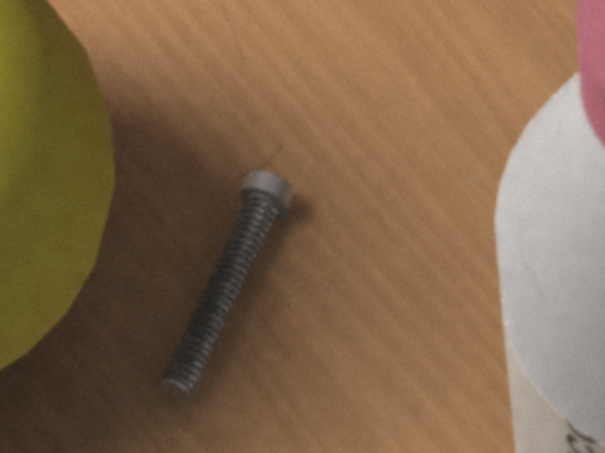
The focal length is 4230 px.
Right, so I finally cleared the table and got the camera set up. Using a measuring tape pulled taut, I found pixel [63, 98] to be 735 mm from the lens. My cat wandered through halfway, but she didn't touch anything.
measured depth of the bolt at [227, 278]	776 mm
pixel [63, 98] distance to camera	735 mm
